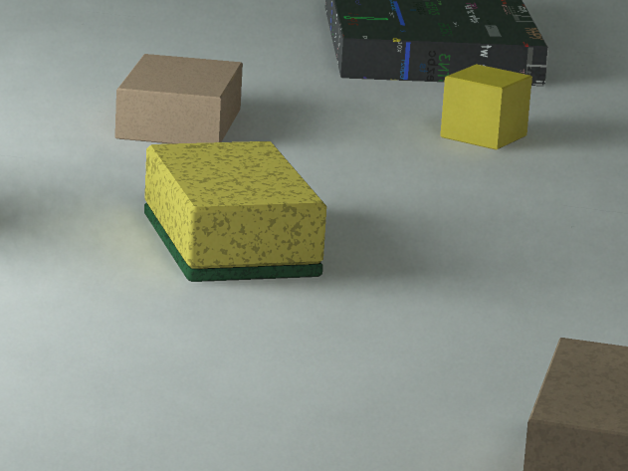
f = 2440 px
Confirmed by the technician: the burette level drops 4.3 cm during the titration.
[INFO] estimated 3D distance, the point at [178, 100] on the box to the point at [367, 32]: 19.7 cm
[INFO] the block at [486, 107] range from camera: 131.7 cm
